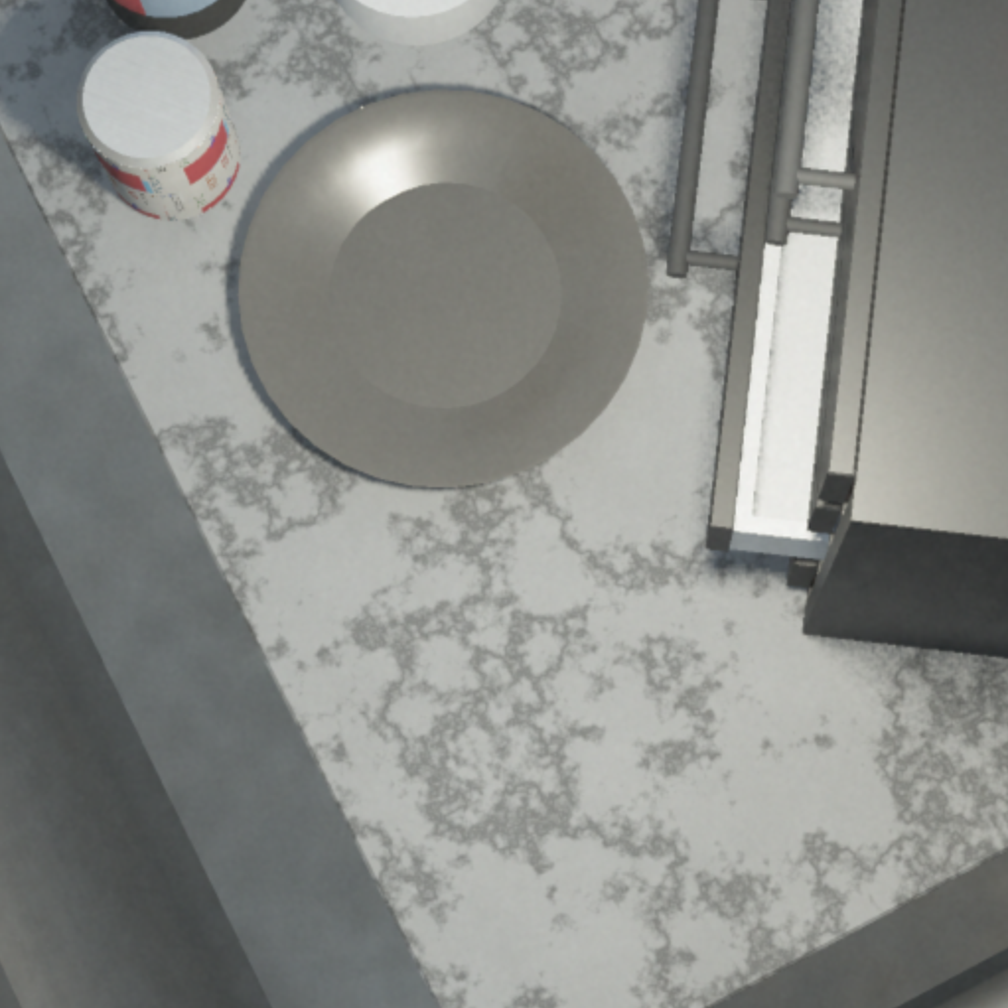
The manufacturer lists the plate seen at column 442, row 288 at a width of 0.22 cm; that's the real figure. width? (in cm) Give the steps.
0.22 cm can't be right, so I'll go by the picture.
Depth: about 171.1 cm
Edges: (239, 288), (648, 288)
Apparent size = 648 - 239 = 409 px
Focal length: about 3180 px
Actual size = depth * apparent size / focal length = 171.1 * 409 / 3180 = 22.0 cm
